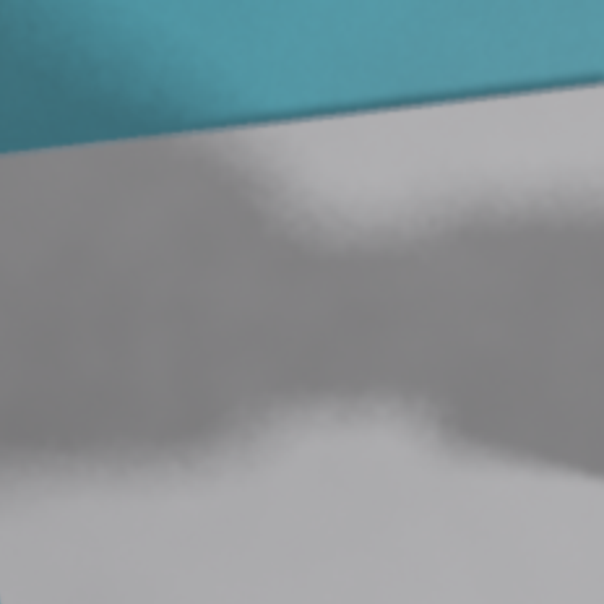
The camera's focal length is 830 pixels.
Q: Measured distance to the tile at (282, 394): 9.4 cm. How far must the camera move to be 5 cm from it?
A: 4.4 cm
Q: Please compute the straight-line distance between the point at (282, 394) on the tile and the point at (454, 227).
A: approximately 2.7 cm
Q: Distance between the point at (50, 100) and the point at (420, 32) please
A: approximately 3.7 cm
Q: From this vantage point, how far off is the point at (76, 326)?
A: approximately 9 cm
